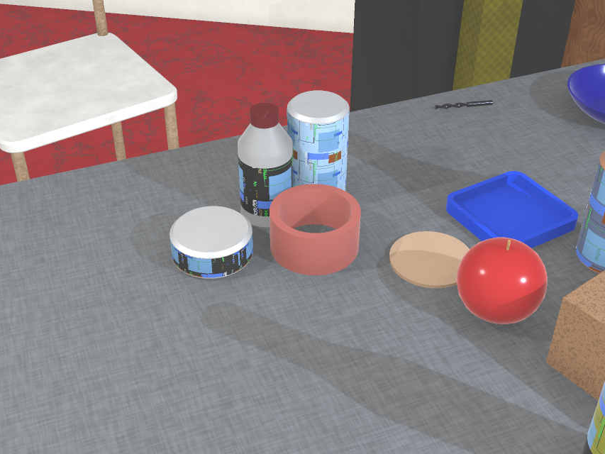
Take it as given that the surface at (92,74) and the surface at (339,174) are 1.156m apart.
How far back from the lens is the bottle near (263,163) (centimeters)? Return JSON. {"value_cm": 76.1}
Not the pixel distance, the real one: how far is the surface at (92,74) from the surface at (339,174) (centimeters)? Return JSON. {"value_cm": 115.6}
